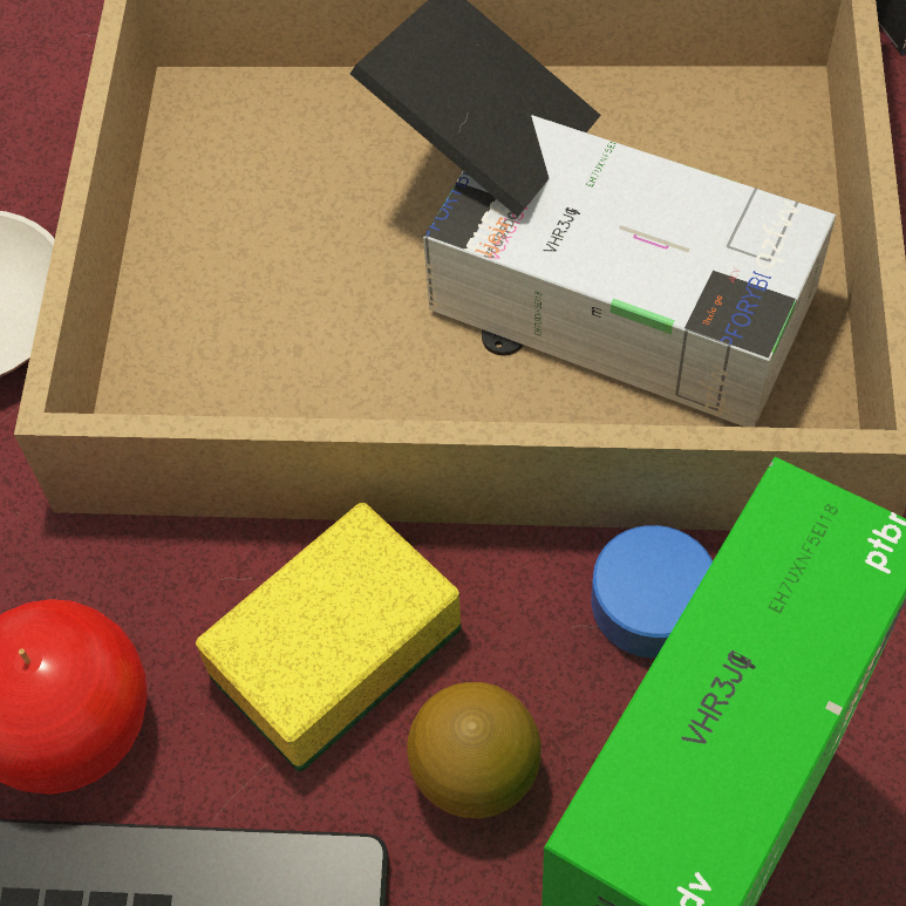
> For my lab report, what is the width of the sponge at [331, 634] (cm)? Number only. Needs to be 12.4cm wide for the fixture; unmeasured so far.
7.3
